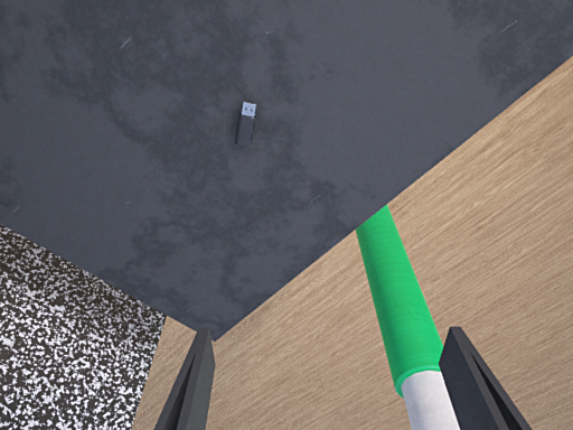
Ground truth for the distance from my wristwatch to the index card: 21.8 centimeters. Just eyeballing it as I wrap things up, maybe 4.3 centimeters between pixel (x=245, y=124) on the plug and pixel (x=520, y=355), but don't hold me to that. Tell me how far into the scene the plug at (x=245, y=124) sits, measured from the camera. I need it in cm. 38.2 centimeters
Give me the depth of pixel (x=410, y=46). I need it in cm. 35.4 centimeters
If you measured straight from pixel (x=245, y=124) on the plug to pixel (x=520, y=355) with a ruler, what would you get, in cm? 198.7 centimeters
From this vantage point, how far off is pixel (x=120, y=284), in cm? 51 centimeters
